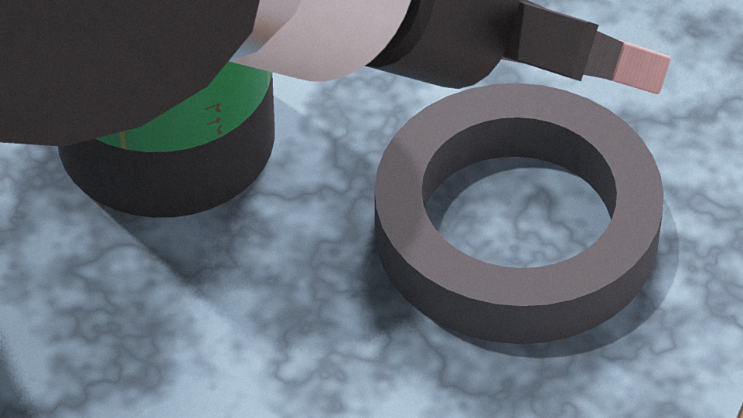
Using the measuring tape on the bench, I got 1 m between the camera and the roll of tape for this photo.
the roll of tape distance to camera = 1 m.
